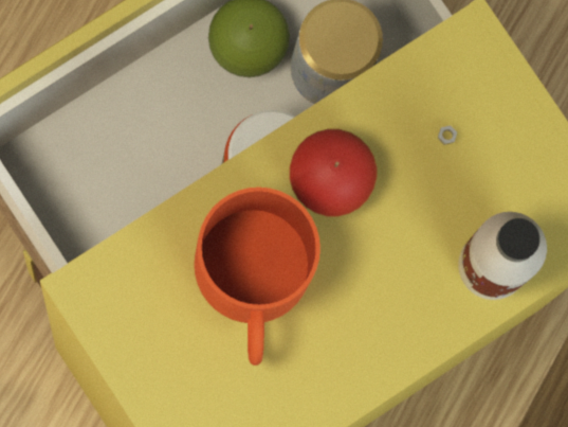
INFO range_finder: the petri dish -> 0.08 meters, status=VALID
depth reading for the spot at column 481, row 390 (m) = 2.57
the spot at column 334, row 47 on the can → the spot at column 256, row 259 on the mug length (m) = 0.19
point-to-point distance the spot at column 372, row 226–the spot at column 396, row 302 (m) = 0.06
